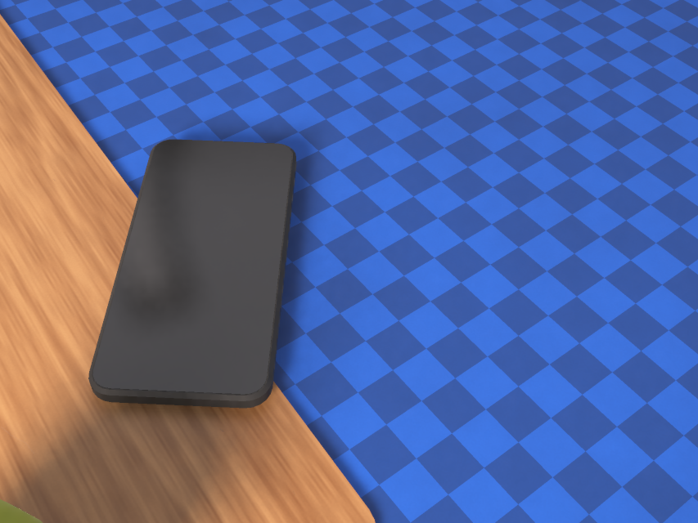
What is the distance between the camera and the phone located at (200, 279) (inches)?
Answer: 13.7
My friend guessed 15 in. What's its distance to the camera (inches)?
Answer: 13.7
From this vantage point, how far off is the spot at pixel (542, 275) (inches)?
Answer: 14.5
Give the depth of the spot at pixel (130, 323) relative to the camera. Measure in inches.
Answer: 13
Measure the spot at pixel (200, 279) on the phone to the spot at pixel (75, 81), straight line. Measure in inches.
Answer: 6.6
